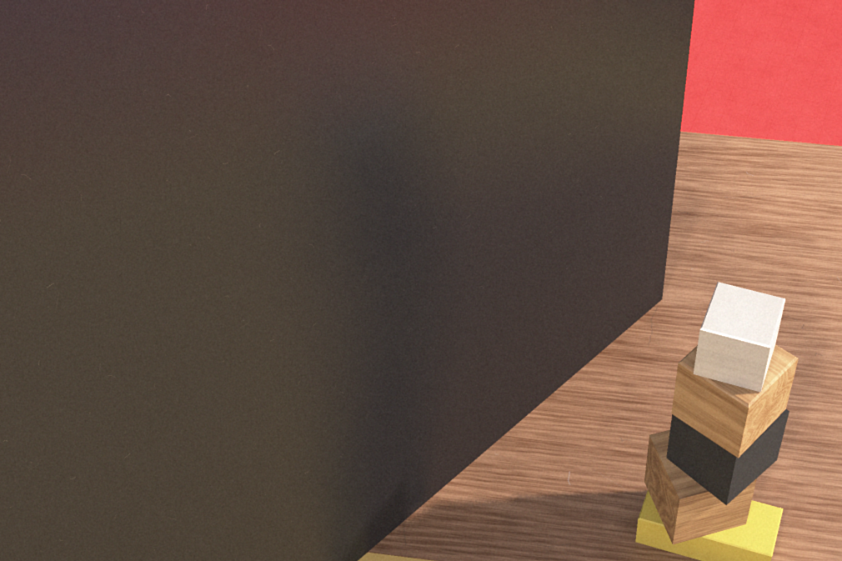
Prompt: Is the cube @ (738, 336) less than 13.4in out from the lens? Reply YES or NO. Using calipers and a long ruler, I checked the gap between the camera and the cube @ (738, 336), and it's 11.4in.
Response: YES.

